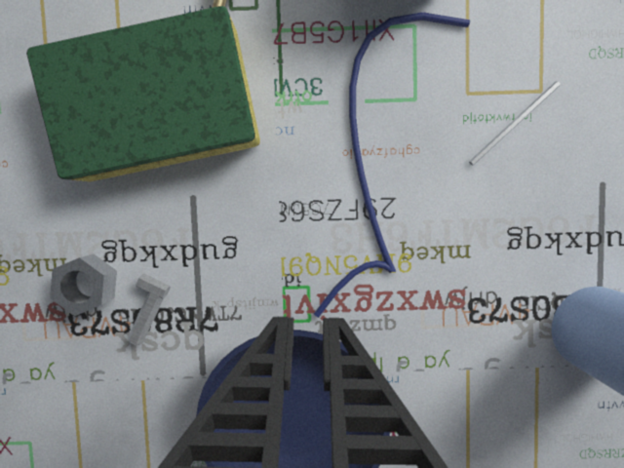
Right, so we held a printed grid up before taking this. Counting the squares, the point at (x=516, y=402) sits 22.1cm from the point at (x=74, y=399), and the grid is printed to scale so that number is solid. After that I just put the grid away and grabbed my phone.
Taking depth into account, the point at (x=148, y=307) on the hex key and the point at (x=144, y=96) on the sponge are 9.5cm apart.
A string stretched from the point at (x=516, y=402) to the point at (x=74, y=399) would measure 22.1cm.
